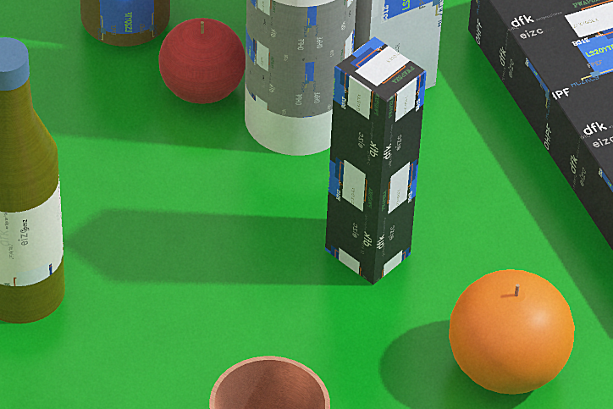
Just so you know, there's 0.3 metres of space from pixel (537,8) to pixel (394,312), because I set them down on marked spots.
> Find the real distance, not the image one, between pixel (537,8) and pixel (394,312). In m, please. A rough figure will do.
0.3 metres
